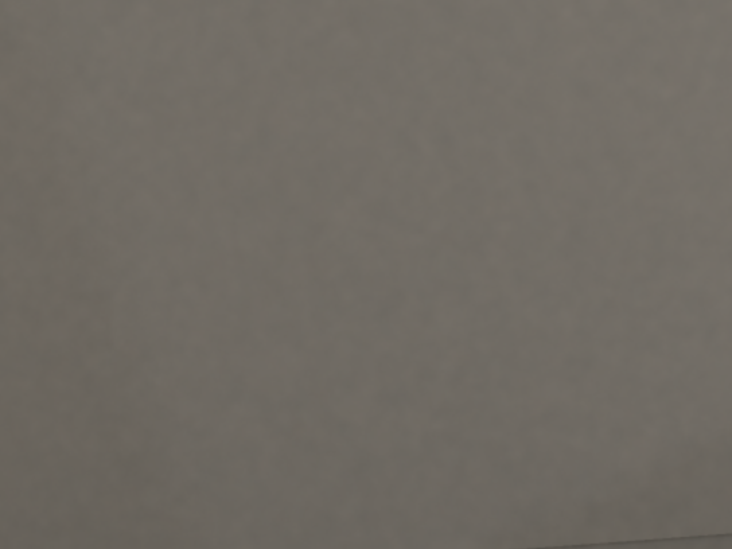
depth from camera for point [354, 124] 16.9 inches
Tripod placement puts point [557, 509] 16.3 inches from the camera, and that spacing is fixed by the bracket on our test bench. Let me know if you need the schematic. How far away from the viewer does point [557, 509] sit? 16.3 inches
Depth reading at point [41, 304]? 16 inches
